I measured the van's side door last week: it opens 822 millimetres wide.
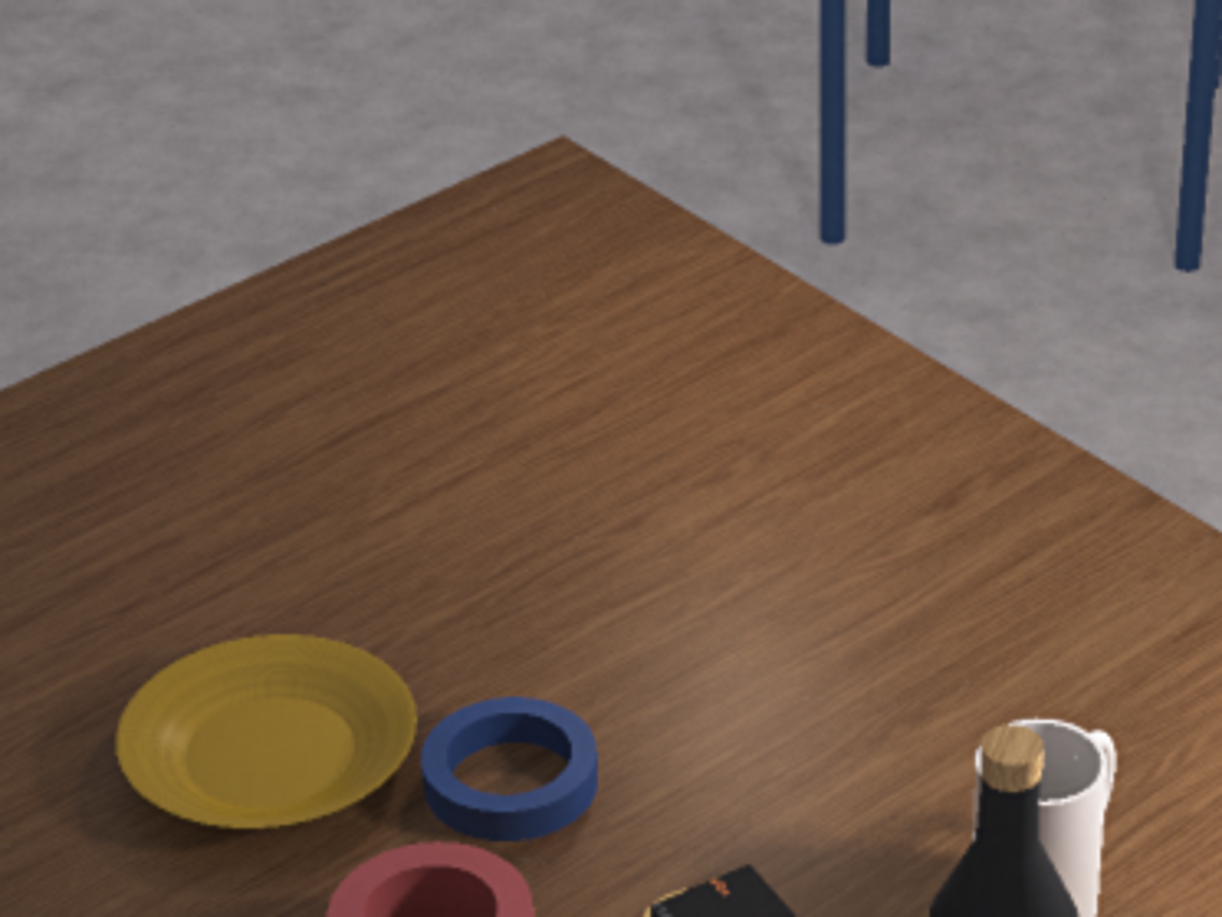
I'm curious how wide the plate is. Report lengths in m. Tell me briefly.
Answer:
Probably around 0.18 metres.
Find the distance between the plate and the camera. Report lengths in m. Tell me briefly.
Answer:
That's 2.14 metres.
